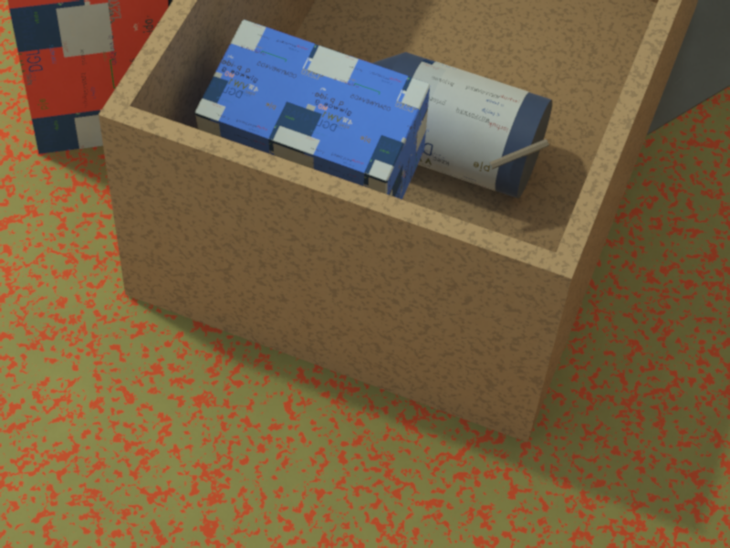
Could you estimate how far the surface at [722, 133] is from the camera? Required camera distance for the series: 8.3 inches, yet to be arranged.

41.9 inches

